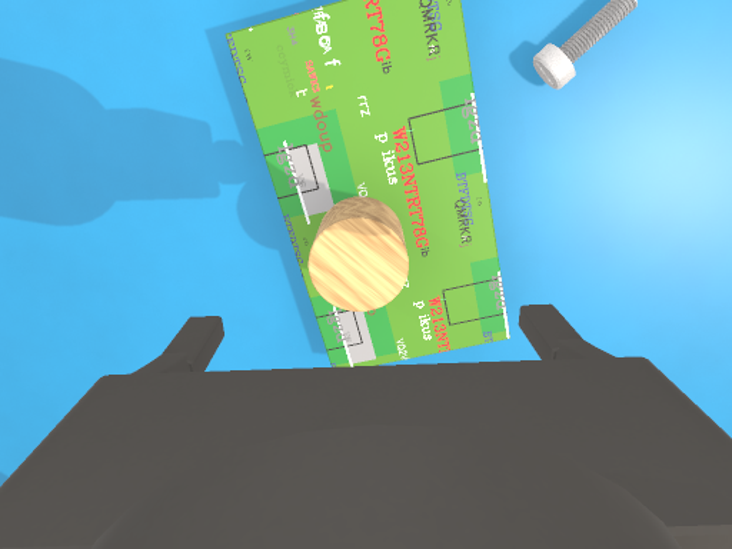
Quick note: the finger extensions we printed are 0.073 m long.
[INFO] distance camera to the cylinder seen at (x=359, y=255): 0.192 m
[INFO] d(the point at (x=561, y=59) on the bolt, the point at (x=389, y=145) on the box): 0.083 m
